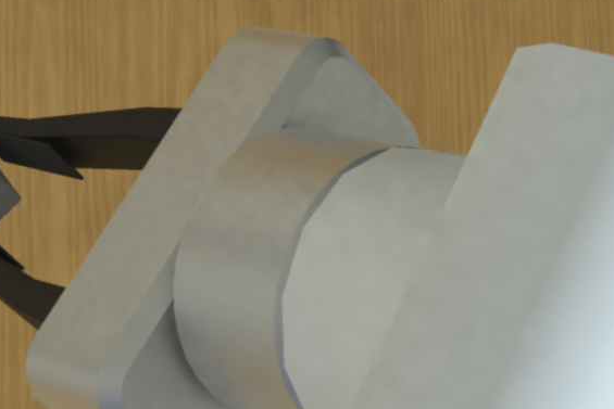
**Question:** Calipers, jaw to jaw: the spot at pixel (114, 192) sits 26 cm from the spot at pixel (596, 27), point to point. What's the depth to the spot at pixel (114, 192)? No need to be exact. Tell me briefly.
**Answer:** Depth: 123 cm.

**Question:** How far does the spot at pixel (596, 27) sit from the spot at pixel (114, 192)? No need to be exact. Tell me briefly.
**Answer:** Straight line: 26 cm.

